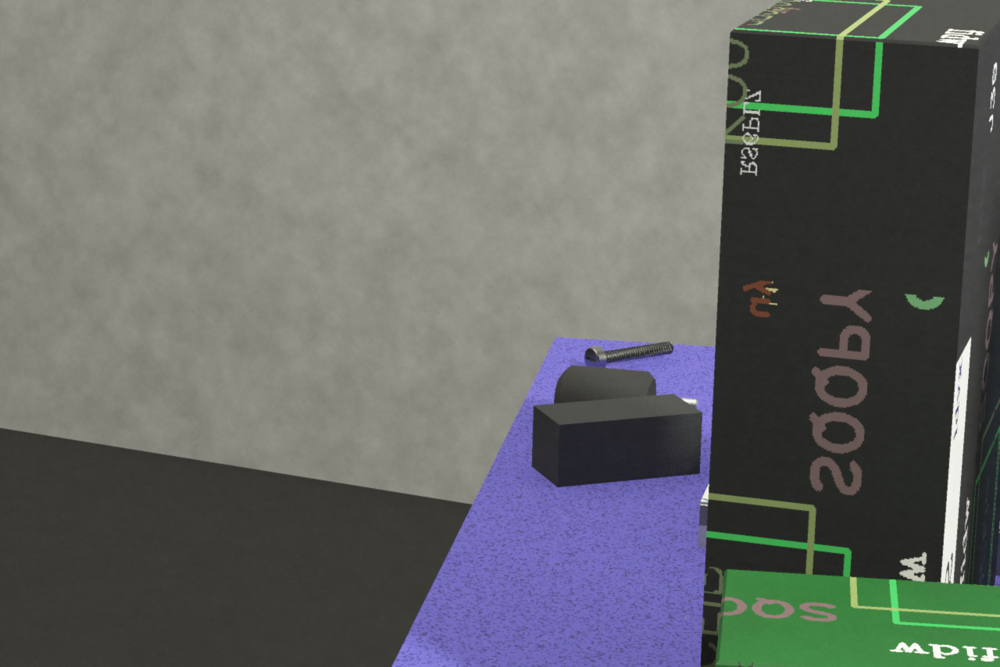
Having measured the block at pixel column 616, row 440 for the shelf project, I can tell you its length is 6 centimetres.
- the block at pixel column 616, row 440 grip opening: 3 centimetres
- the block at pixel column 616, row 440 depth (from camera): 90.5 centimetres
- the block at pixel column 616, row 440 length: 6 centimetres
